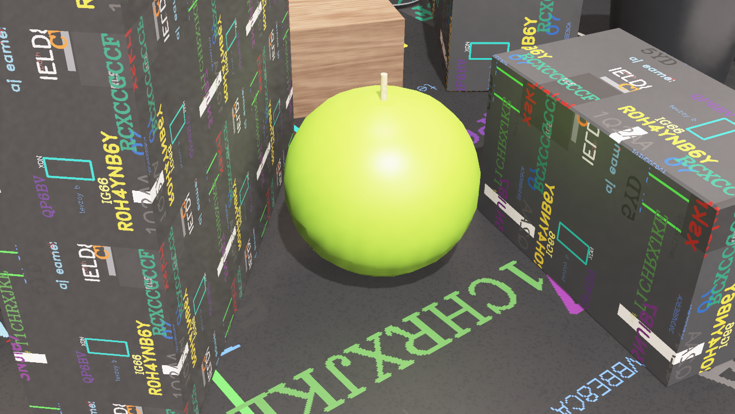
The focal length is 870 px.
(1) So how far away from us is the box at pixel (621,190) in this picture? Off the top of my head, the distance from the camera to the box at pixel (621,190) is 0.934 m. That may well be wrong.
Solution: 0.295 m.
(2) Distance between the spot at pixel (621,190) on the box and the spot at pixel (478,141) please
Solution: 0.149 m.
